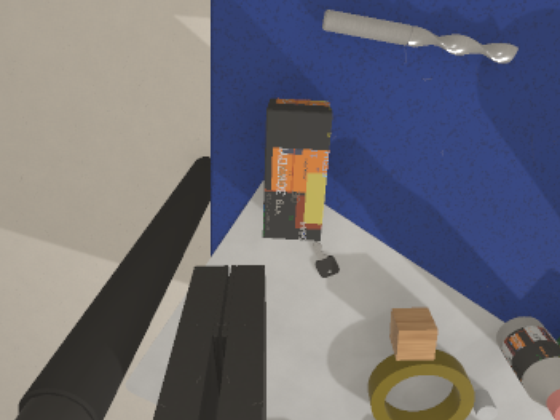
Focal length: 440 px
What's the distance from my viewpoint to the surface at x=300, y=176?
Roughly 12.5 inches
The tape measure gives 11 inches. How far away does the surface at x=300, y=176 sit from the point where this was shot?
11 inches
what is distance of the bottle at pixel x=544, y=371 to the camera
Roughly 12.2 inches
